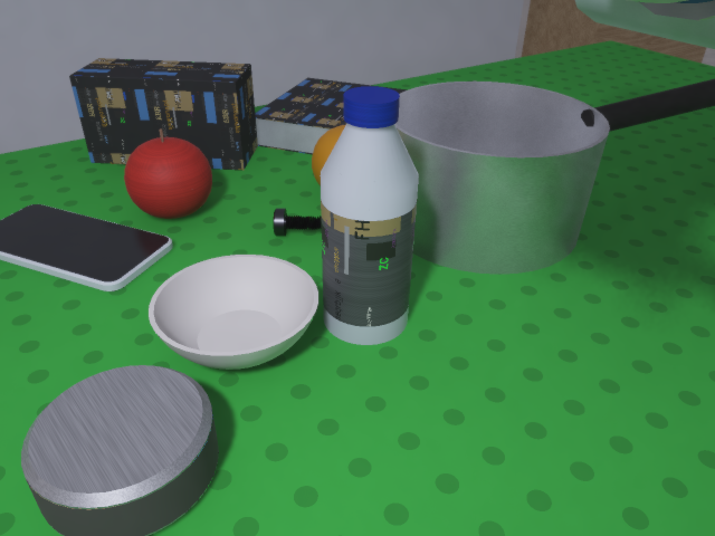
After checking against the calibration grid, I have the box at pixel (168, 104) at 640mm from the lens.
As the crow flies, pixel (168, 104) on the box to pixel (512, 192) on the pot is 386mm.
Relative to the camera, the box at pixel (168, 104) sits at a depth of 640mm.
